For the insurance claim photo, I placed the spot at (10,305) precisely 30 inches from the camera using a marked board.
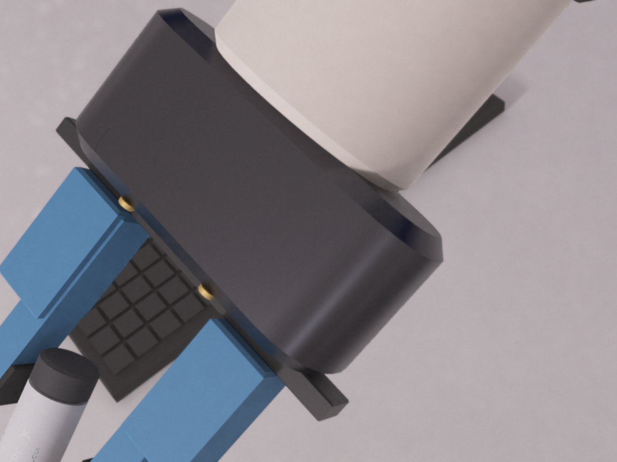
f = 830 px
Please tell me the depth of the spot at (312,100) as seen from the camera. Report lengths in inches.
9.2

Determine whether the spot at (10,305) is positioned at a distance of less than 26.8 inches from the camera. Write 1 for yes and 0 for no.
0

